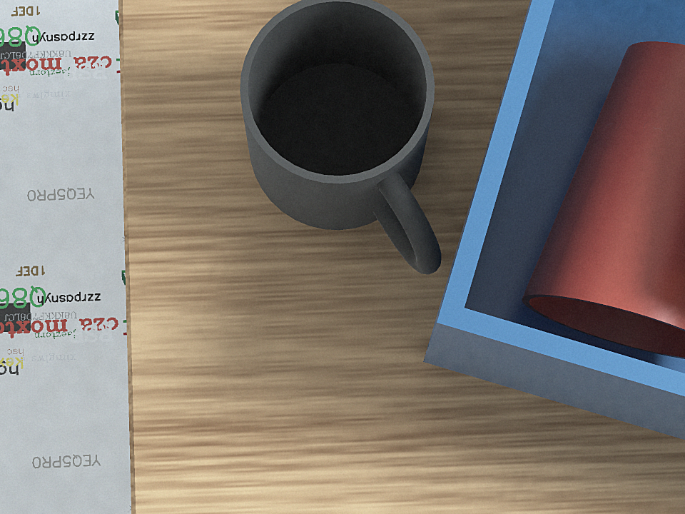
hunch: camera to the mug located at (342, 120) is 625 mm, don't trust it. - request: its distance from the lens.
952 mm from the camera.
